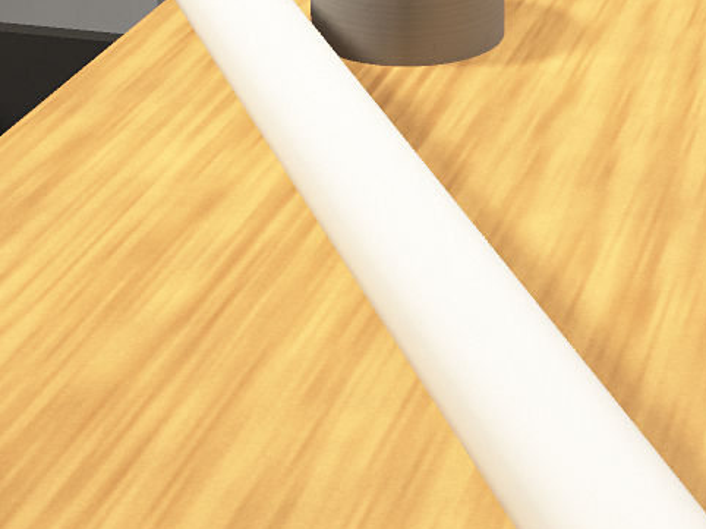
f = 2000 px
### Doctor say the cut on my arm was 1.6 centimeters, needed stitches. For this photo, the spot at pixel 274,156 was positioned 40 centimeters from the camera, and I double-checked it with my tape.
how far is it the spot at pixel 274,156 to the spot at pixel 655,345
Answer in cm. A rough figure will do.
10 centimeters.

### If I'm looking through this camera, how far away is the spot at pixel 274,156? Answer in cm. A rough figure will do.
40 centimeters.

